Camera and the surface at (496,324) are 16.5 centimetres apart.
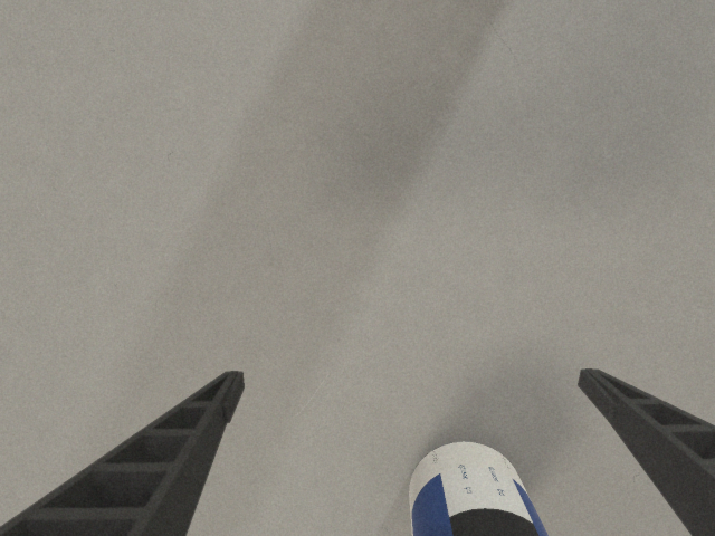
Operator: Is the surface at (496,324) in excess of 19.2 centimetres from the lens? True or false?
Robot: false
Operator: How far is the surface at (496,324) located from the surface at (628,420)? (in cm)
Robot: 9.1 centimetres
